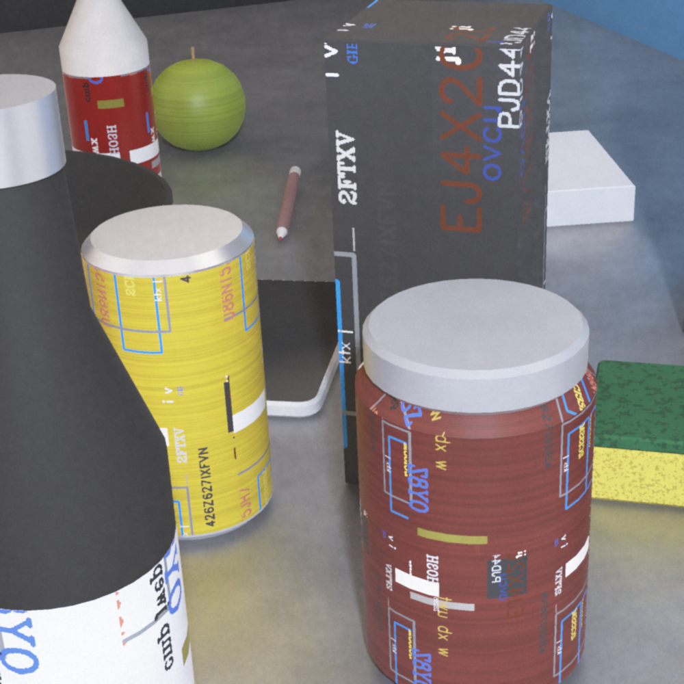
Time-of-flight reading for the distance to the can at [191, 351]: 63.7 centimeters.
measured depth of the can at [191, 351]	63.7 centimeters
